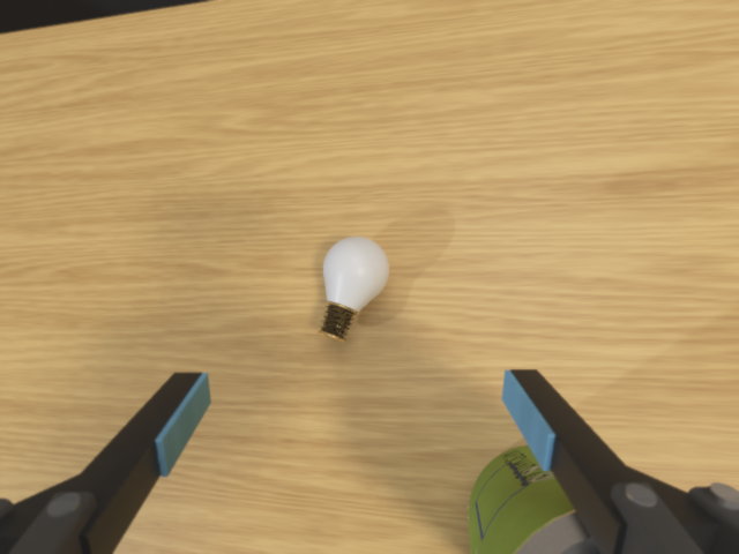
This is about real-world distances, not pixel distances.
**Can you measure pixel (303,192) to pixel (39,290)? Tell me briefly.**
The 3D distance between pixel (303,192) and pixel (39,290) comes to 0.19 meters.

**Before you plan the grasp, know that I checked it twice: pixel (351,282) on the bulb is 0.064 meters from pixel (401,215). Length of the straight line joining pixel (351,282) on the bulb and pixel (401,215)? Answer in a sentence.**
Going straight from pixel (351,282) on the bulb to pixel (401,215) covers 0.064 meters.

